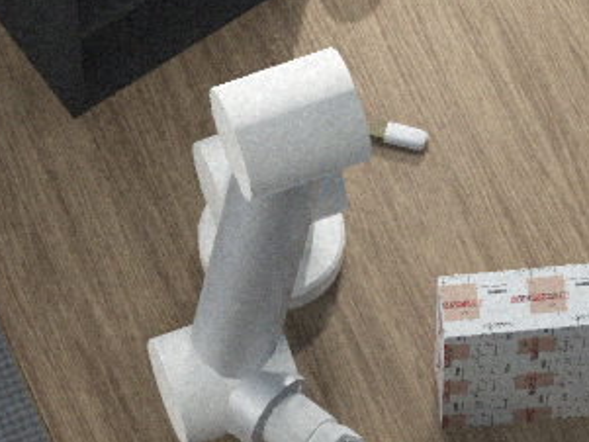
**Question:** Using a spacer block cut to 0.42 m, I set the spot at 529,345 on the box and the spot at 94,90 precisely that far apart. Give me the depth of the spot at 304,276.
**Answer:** About 4.17 m.

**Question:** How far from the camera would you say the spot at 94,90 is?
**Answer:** About 4.25 m.

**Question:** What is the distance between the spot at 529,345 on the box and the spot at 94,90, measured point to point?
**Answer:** 0.42 m.

